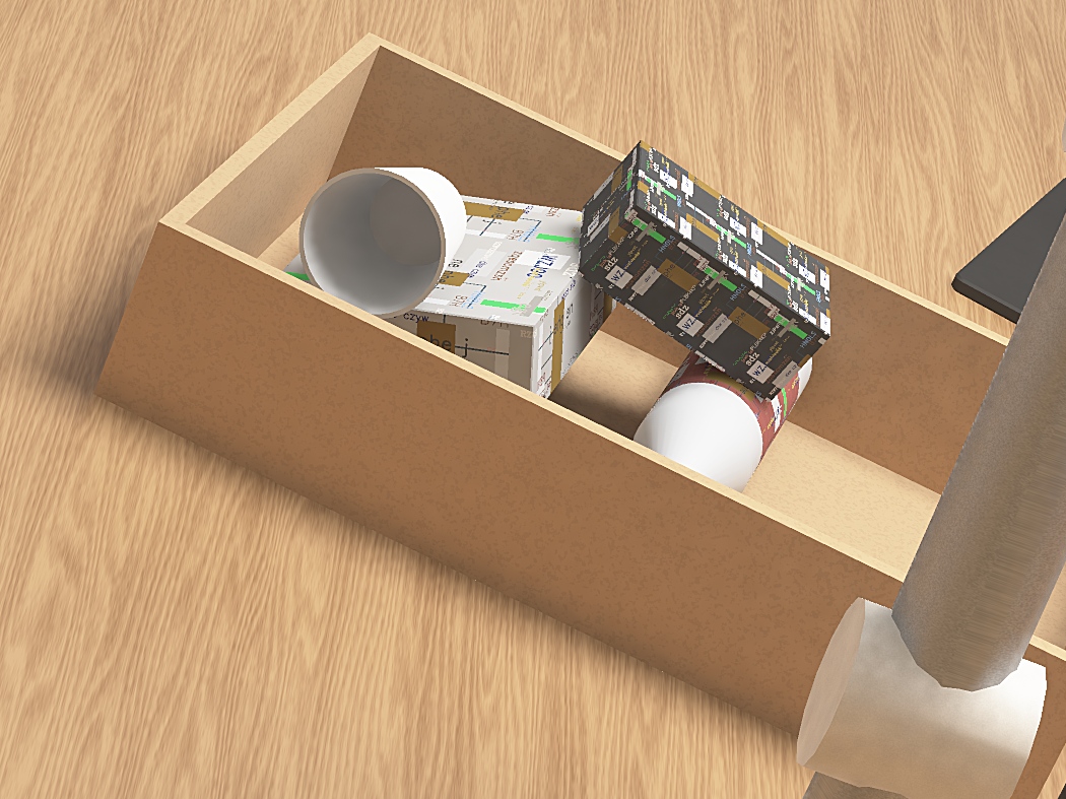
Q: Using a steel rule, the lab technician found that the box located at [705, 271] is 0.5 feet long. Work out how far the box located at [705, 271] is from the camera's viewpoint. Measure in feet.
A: That's 7.4 feet.
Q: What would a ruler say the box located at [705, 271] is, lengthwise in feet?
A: 0.5 feet end to end.
